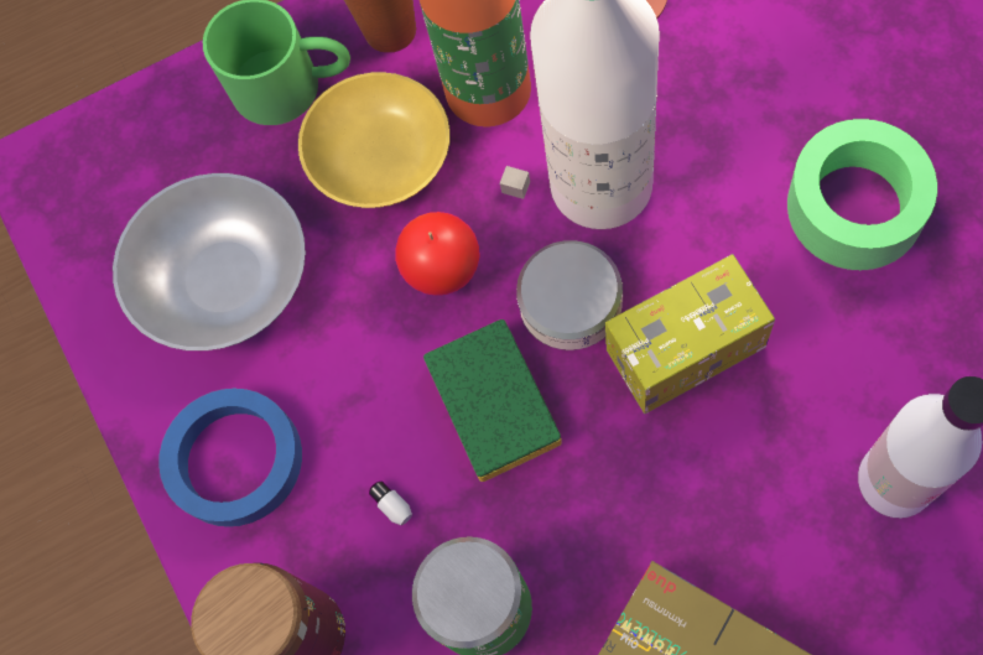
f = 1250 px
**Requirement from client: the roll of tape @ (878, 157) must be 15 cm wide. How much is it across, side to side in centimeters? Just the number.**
11.3

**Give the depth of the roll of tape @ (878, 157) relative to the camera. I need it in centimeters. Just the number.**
104.6

